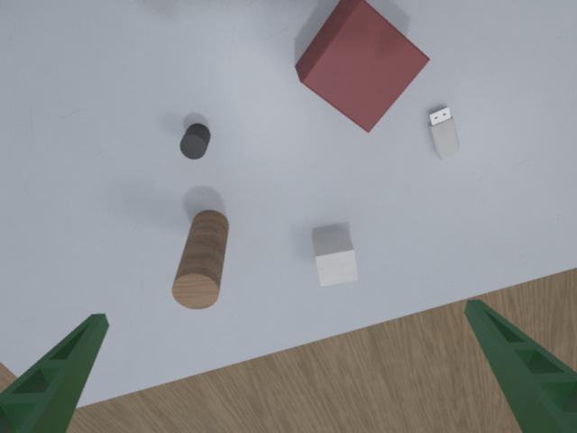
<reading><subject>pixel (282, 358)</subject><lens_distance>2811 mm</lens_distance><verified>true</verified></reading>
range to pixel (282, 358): 2811 mm
